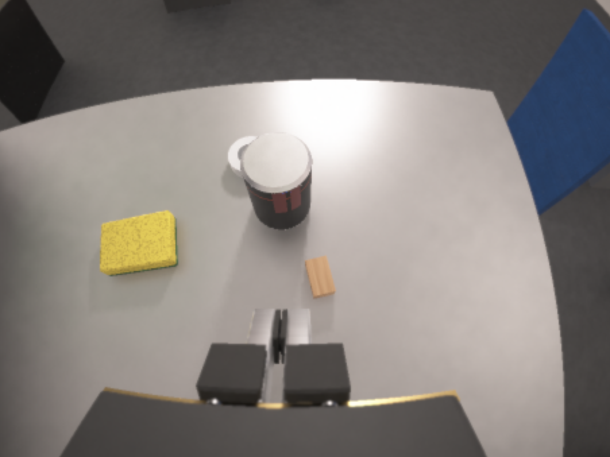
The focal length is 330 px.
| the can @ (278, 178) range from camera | 32 cm |
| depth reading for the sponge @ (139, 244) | 38 cm |
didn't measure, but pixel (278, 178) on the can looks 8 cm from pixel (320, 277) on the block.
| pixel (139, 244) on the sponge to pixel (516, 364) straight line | 51 cm |
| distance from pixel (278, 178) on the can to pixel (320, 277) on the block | 13 cm |
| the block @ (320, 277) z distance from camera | 37 cm |
